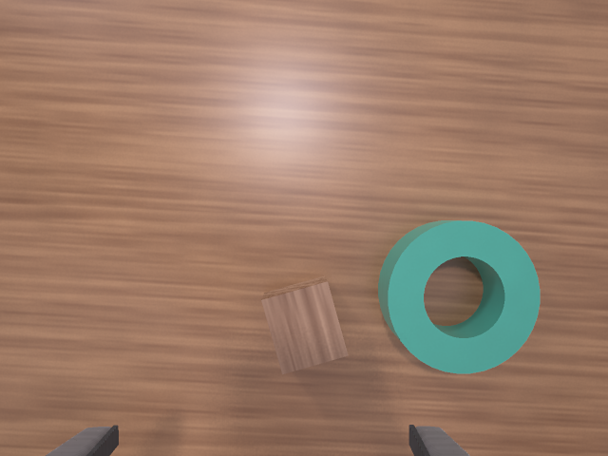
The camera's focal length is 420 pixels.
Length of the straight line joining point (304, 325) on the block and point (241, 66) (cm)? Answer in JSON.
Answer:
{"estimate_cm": 11.1}
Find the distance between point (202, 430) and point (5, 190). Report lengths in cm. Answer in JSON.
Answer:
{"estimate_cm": 13.2}
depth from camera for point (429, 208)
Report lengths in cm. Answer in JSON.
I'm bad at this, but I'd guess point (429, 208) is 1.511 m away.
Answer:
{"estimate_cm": 18.3}
